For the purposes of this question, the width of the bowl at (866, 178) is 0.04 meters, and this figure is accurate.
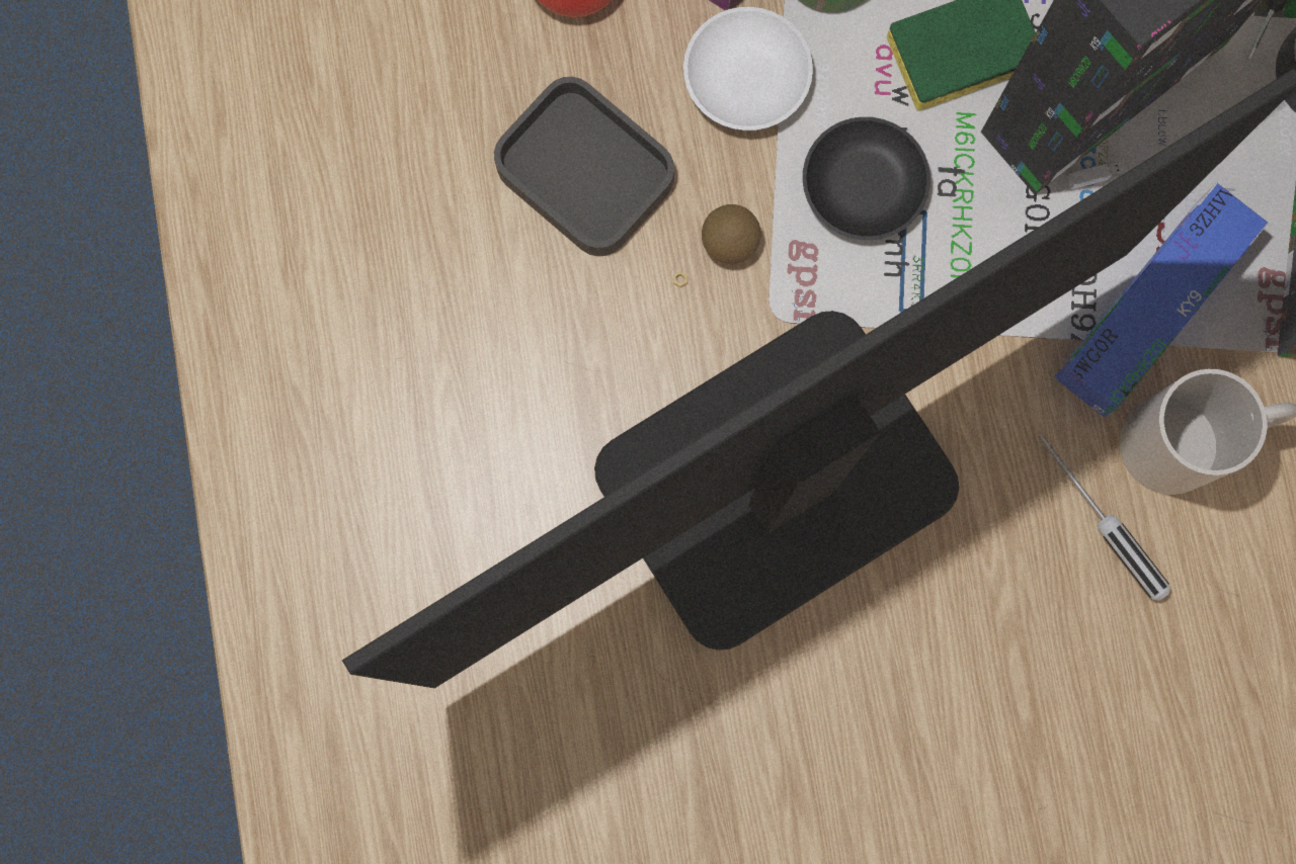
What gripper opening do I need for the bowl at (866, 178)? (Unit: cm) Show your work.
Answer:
Physical size ≈ 4.0 cm (your figure)
There's nothing to calculate: the width is 4.0 cm.
